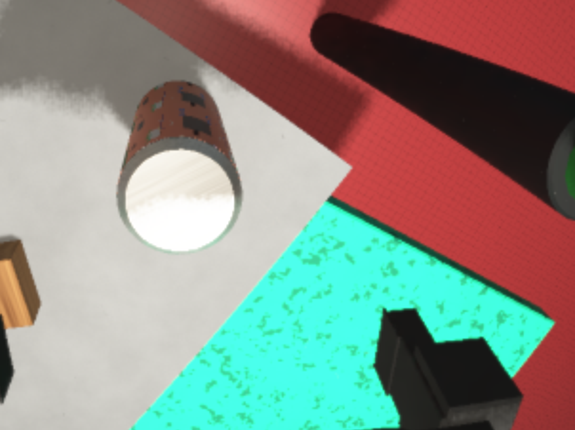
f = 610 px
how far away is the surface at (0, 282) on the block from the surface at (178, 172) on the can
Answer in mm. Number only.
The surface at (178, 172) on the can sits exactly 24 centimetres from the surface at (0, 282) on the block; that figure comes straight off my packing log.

240

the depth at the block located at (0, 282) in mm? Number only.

448

